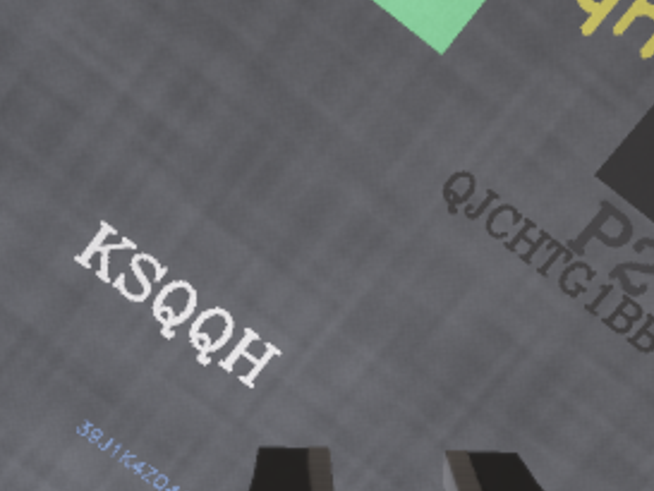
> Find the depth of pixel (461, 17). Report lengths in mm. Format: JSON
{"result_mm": 193}
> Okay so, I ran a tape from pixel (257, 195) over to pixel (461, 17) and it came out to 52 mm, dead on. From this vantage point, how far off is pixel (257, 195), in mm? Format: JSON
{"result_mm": 201}
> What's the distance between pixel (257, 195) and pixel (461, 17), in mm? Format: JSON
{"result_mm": 52}
